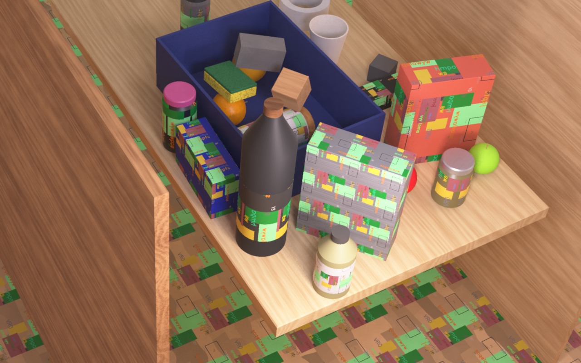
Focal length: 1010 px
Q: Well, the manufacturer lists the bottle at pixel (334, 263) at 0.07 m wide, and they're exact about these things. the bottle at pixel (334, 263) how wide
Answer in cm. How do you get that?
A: Actual span ≈ 7.0 cm, as given
No estimate is needed, so the answer is 7.0 cm.
